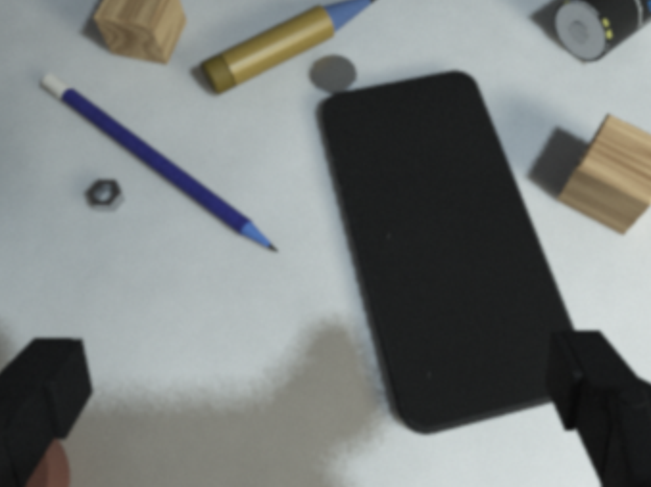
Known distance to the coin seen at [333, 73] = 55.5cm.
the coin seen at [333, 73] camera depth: 55.5cm
